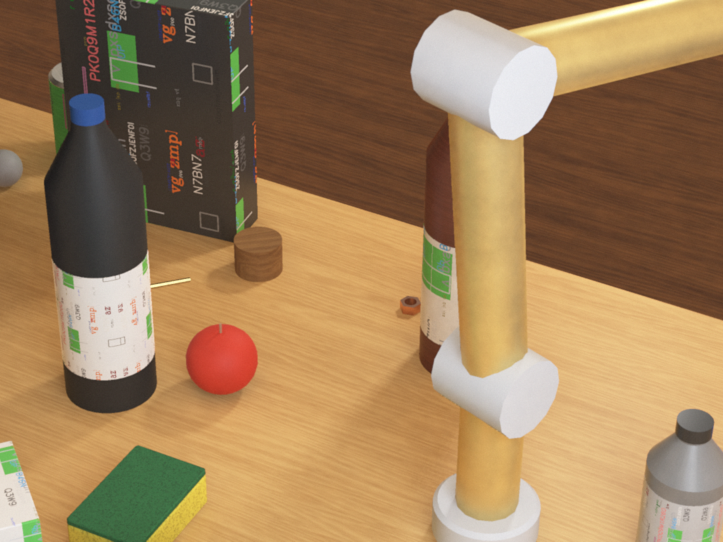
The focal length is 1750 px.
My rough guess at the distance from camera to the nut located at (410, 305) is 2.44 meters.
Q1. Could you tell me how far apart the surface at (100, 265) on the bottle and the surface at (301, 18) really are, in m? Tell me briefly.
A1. About 2.9 meters, straight-line.

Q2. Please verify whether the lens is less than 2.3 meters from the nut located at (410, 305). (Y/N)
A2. Y

